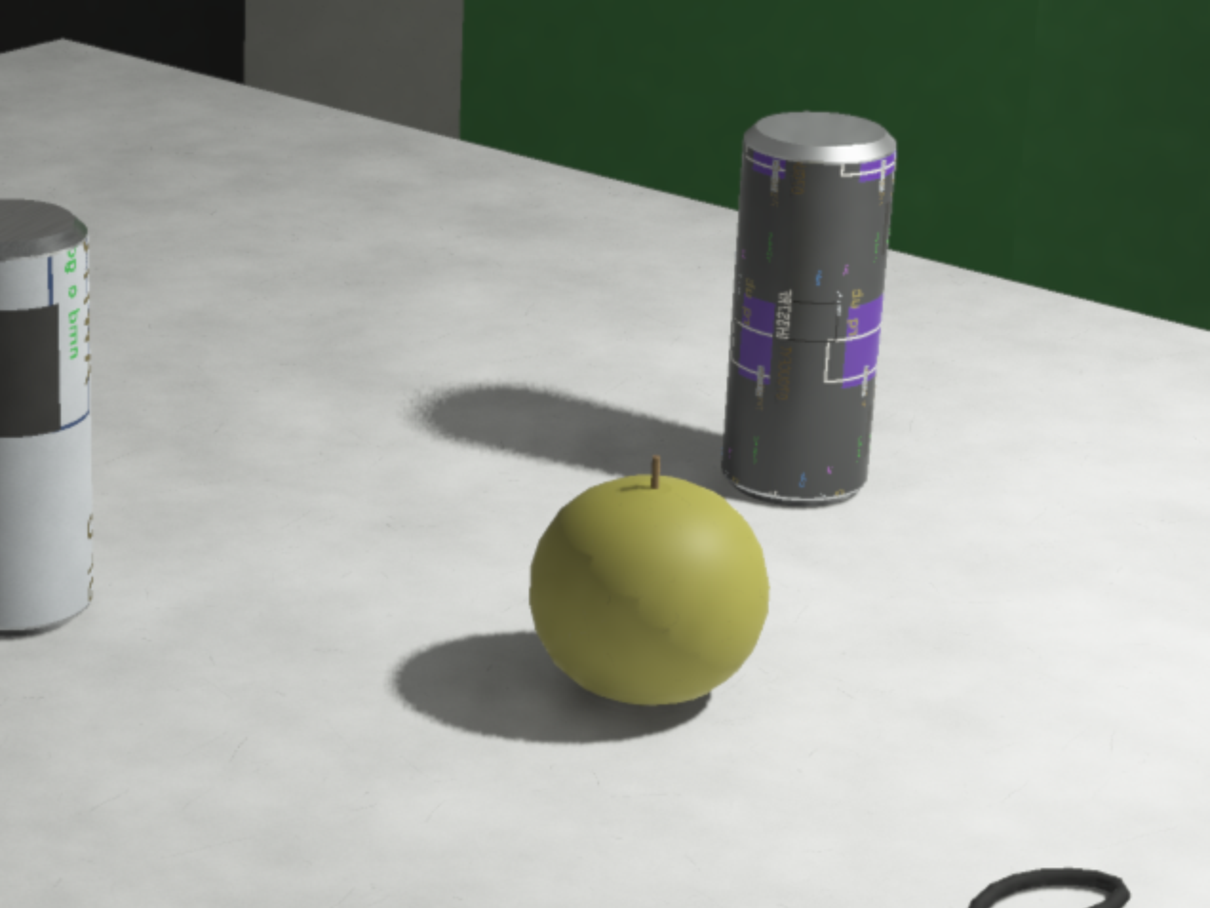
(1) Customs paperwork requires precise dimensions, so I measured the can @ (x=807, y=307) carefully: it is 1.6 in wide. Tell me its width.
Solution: 1.6 in
